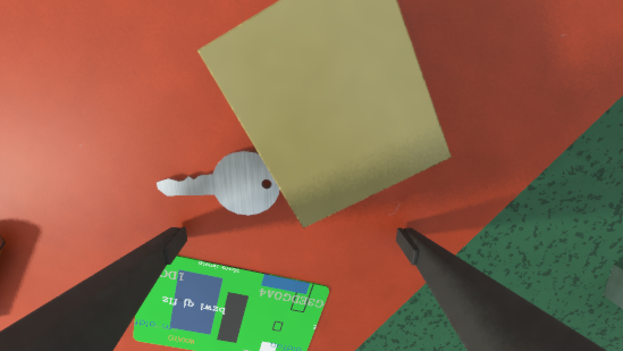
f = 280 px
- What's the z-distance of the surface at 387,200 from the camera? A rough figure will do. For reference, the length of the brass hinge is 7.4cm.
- Roughly 12cm
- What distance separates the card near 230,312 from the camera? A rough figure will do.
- Roughly 13cm
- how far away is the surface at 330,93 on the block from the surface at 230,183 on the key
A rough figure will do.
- Roughly 6cm
